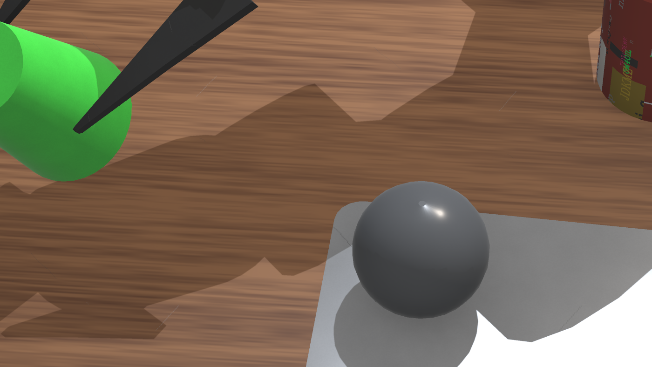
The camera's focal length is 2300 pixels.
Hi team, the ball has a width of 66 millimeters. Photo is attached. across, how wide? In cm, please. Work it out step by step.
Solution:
Physical span = 6.6 cm (from the question)
Answer: 6.6 cm
